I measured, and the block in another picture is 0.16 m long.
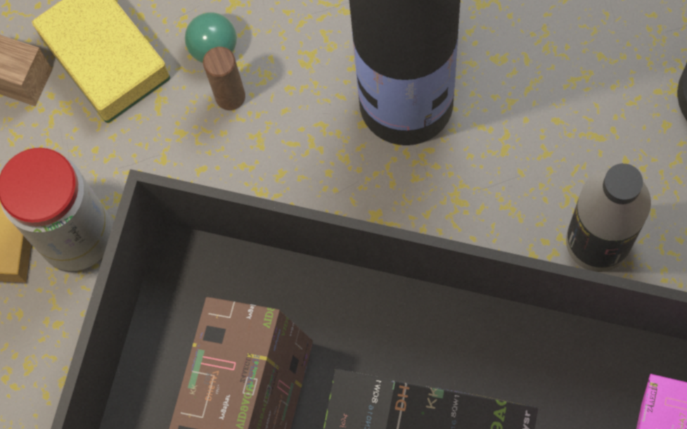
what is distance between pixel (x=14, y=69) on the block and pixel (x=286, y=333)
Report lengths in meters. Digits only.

0.36

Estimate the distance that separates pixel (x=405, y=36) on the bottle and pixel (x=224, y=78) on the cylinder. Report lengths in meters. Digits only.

0.23

